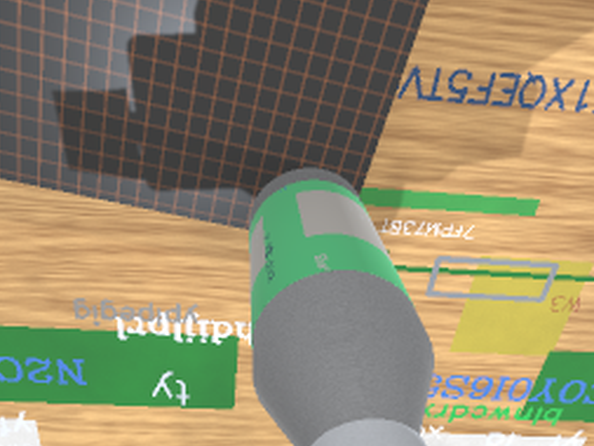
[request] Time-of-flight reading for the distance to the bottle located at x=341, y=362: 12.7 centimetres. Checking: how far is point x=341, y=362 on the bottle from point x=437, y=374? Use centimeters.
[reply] It comes to 18.4 cm.
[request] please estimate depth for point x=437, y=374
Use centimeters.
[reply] The depth is 29 cm.
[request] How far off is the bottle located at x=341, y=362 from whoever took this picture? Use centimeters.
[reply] The answer is 12.7 cm.
